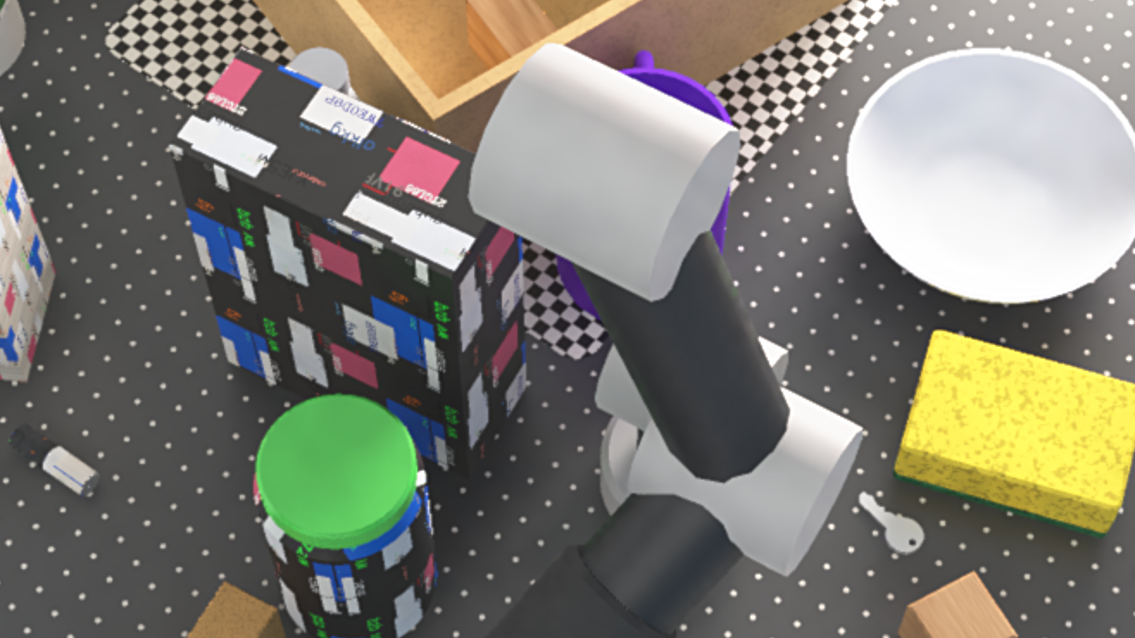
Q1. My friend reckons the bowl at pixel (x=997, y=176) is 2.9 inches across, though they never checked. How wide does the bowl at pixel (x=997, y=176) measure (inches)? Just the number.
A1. 6.3

